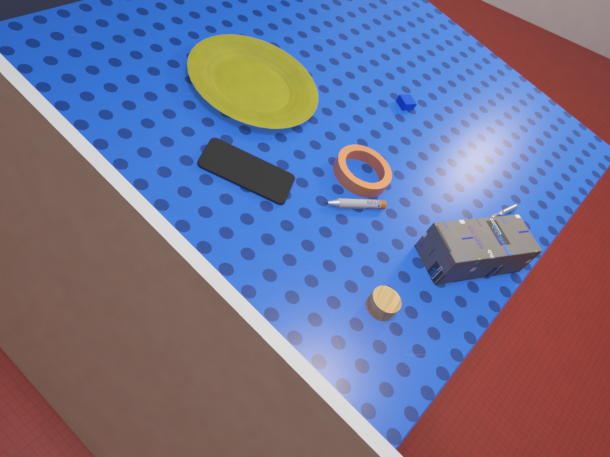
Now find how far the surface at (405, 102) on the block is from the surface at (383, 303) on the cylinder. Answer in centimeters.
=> ~51.5cm.
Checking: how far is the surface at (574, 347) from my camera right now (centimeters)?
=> ~203.1cm.
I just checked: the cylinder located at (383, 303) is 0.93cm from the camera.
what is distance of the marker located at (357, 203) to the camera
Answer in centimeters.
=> ~104.7cm.
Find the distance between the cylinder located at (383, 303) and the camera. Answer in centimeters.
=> It looks closer to 92.2cm, so I'd double-check that 0.93cm.
